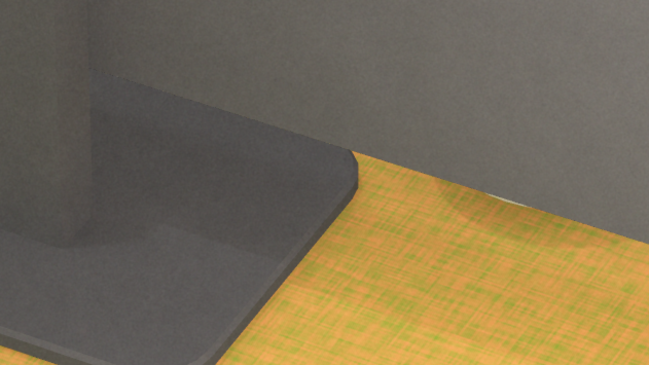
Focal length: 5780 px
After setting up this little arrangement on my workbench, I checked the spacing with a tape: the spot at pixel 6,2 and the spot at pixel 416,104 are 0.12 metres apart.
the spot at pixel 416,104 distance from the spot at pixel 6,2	0.12 metres
